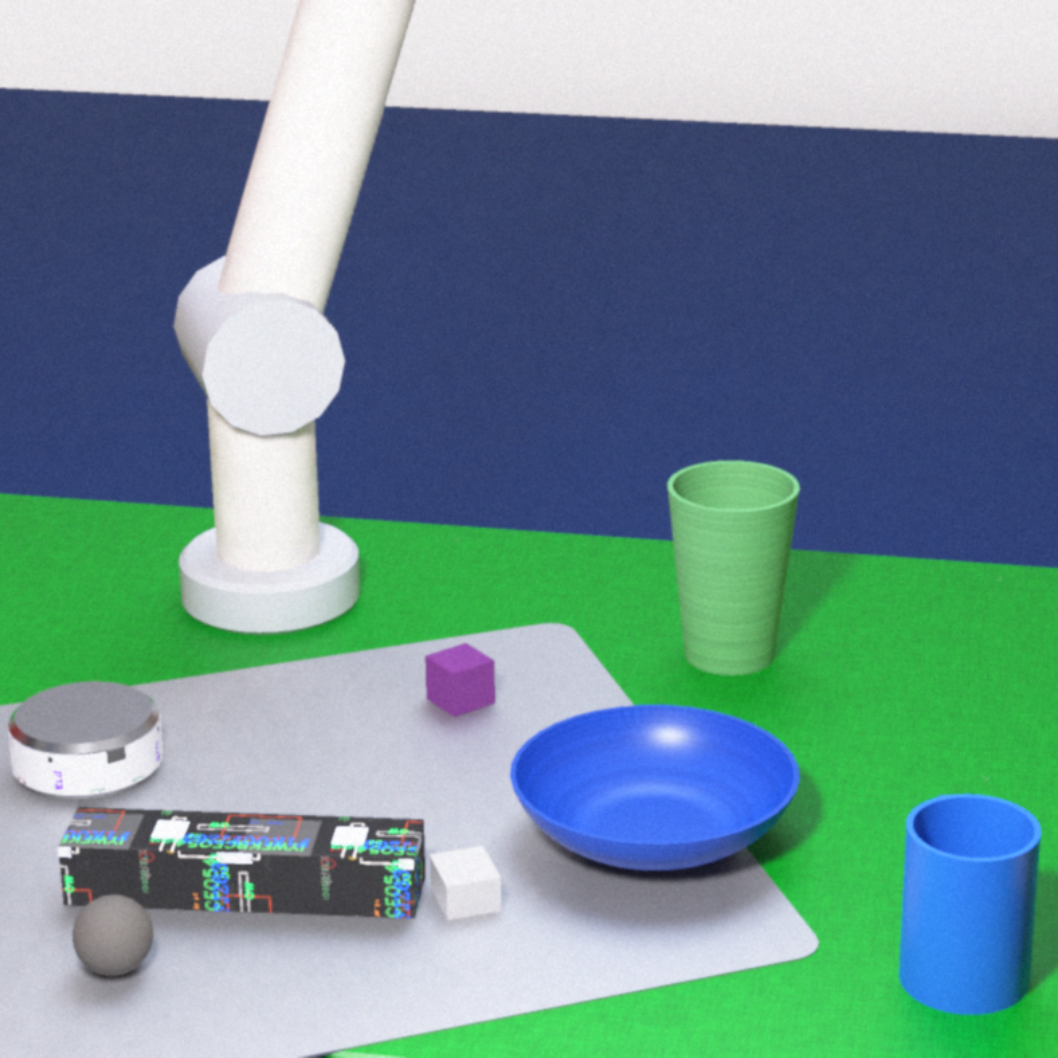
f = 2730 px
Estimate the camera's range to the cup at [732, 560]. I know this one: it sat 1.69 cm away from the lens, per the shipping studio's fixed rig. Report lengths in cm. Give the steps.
1.69 cm can't be right, so I'll go by the picture.
Real span ≈ 13.3 cm
Edges: (733, 461), (733, 674)
Apparent span = 674 − 461 = 213 px
Depth = focal length × real span / apparent span = 2730 × 13.3 / 213 = 170.5 cm
